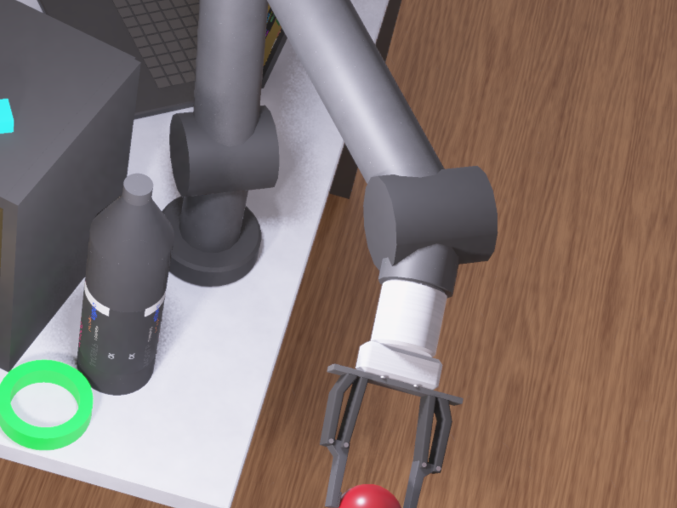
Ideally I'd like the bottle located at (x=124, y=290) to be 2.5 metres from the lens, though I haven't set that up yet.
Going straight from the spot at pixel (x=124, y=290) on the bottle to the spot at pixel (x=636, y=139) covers 1.8 metres.
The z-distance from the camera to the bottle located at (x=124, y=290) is 1.96 metres.
